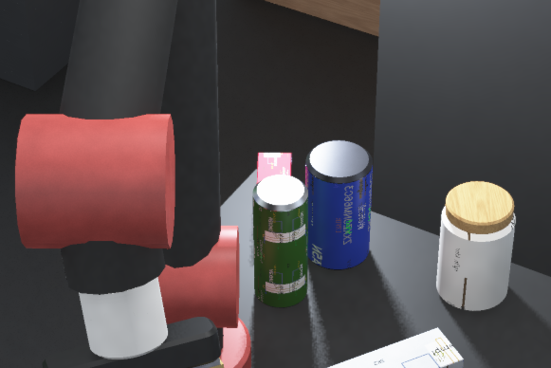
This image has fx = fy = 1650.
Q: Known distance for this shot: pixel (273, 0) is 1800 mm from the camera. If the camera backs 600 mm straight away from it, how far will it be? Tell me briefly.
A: Going by the figure you gave, it's 2400 mm.
